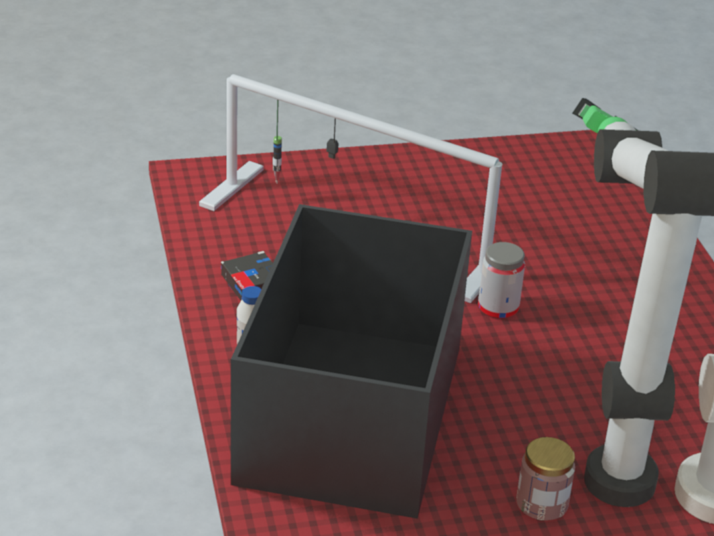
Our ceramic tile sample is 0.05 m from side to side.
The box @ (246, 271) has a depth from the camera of 2.48 m.
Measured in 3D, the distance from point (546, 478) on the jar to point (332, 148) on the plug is 0.77 m.
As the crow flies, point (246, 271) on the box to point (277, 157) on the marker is 0.26 m.
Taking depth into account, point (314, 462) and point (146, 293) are 1.95 m apart.
